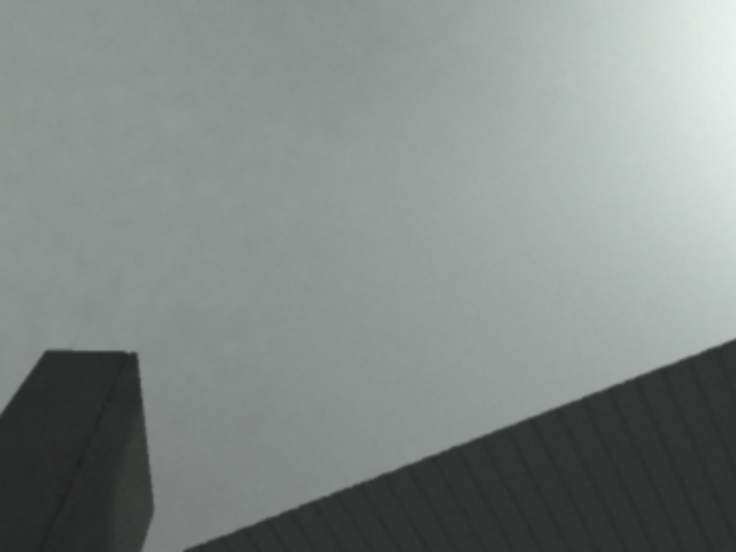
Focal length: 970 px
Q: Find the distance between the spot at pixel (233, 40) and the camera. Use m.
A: The range from the camera to the spot at pixel (233, 40) is 0.252 m.
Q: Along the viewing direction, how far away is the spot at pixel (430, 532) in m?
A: In camera coordinates, the spot at pixel (430, 532) has a depth of 1.292 m.
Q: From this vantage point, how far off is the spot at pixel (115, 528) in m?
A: The spot at pixel (115, 528) sits 0.1 m from the camera.
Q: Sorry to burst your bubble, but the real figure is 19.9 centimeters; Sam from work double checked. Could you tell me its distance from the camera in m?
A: Seen from the camera, the spot at pixel (115, 528) lies at a depth of 0.199 m.
